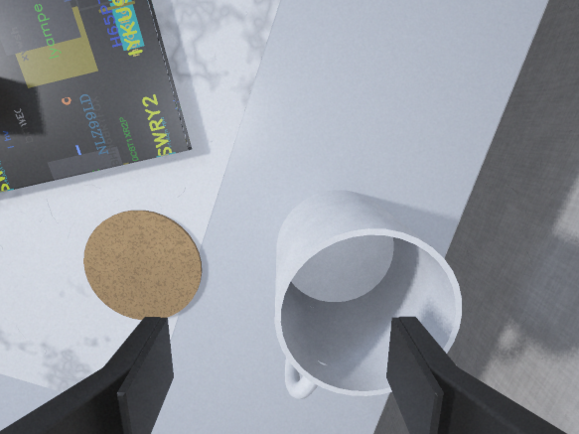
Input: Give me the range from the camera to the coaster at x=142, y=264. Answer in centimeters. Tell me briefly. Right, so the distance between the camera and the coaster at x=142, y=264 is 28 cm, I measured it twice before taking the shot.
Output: Relative to the camera, the coaster at x=142, y=264 sits at a depth of 28 cm.
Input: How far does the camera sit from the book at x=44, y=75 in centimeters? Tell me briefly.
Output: Seen from the camera, the book at x=44, y=75 lies at a depth of 23.9 cm.
